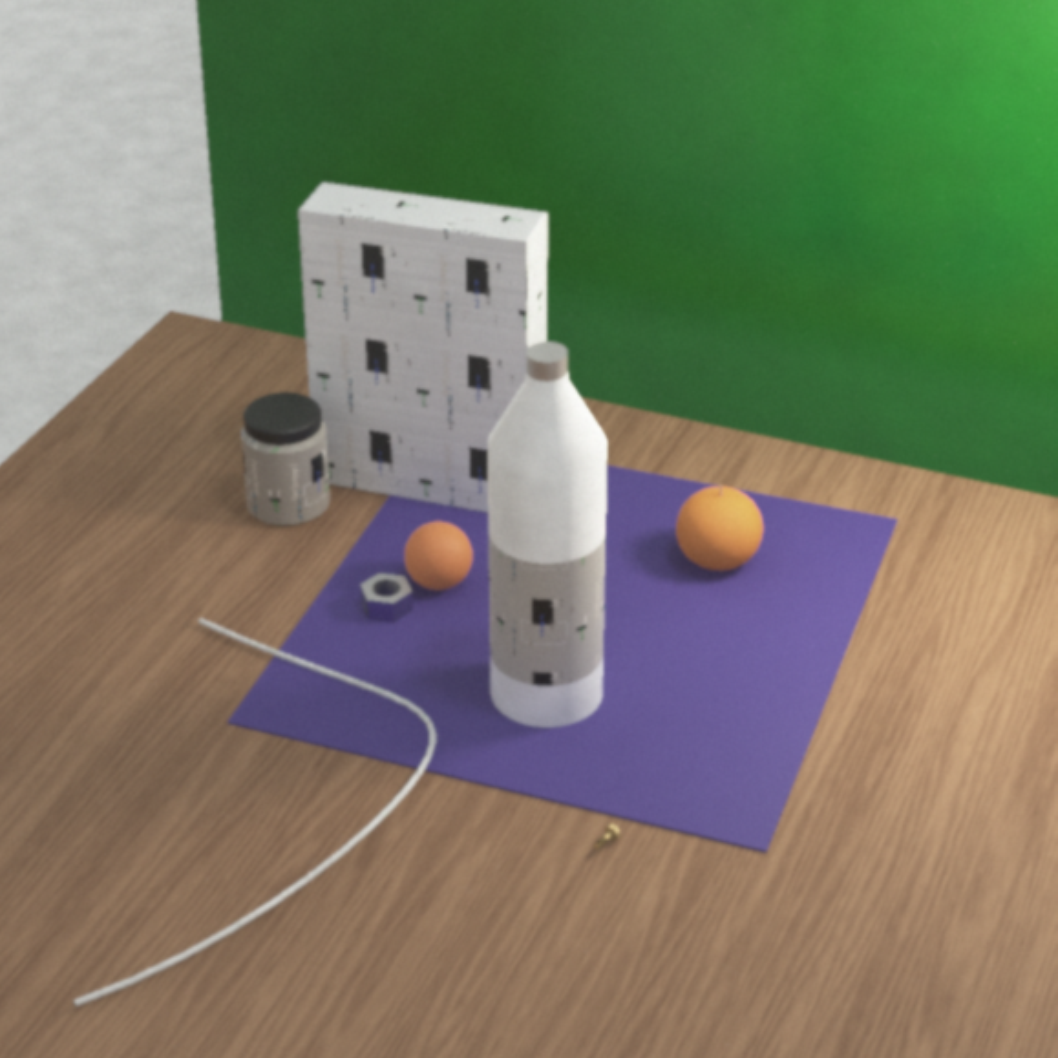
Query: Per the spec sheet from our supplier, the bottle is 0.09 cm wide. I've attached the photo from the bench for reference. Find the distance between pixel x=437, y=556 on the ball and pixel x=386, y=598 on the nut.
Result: about 0.05 m
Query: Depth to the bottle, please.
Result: about 1.77 m
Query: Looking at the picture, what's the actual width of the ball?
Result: about 0.05 m
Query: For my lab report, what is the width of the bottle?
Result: 0.09 cm can't be right. It looks like about 0.09 m.
